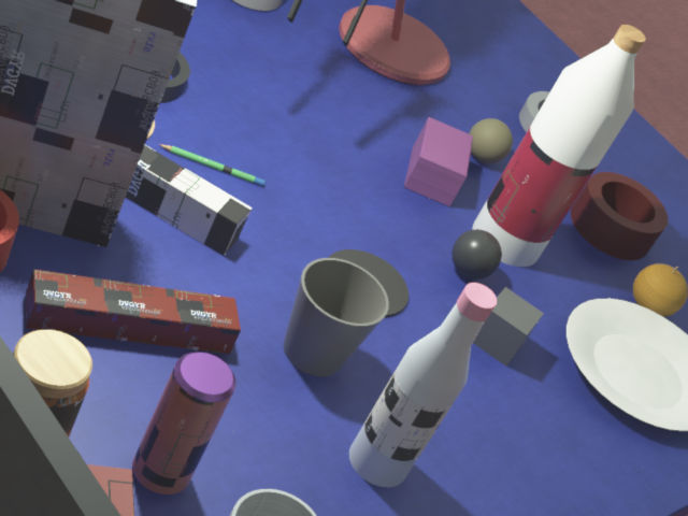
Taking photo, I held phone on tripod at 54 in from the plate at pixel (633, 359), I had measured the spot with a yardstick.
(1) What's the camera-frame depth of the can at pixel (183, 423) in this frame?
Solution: 38.8 in.
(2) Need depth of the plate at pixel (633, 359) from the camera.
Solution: The stated value is 54 in.
